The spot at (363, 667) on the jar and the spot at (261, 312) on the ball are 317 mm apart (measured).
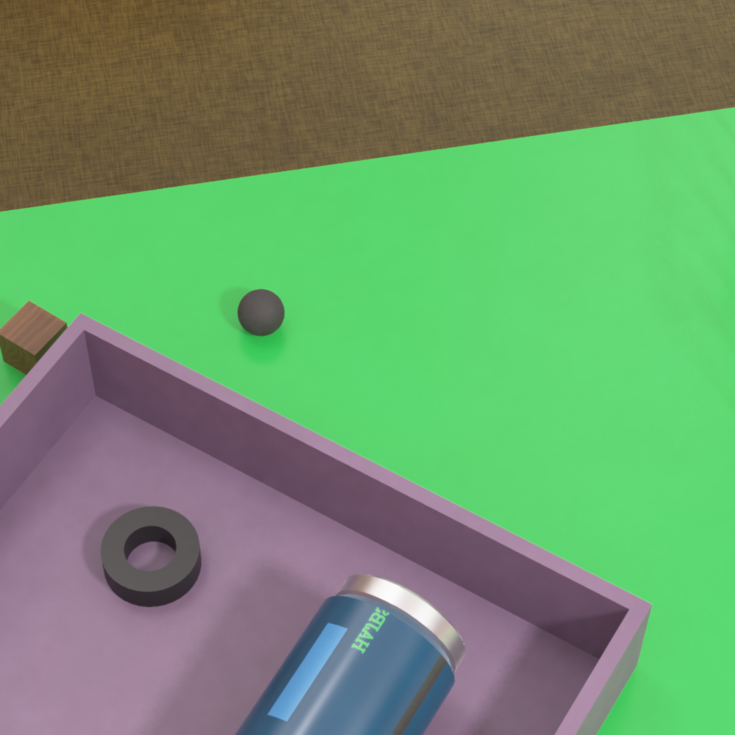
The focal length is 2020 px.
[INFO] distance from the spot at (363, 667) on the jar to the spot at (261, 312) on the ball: 317 mm.
